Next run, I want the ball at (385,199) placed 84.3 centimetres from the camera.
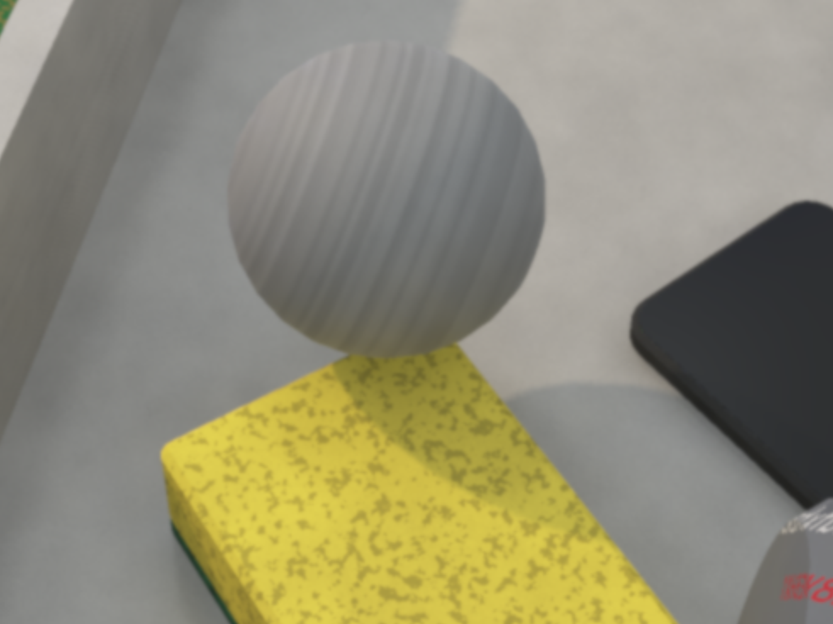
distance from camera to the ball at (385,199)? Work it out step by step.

True span ≈ 7.0 cm
Edge pixels: (228, 200), (545, 200)
Apparent span = 545 − 228 = 317 px
Focal length ≈ 2140 px
Distance from the camera = focal length × true span / apparent span = 2140 × 7.0 / 317 = 47.3 cm
